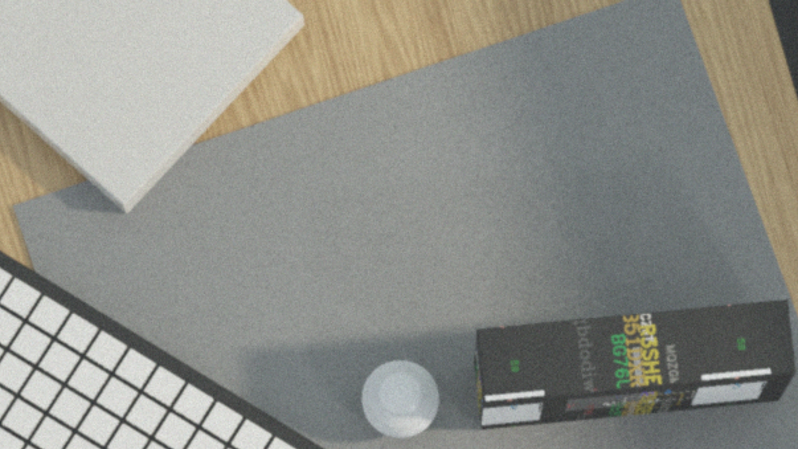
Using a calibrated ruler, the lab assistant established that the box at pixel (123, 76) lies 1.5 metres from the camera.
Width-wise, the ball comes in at 0.03 metres.
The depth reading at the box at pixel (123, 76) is 1.5 metres.
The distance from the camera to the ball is 1.47 metres.
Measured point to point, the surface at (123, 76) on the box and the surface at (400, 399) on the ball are 0.2 metres apart.
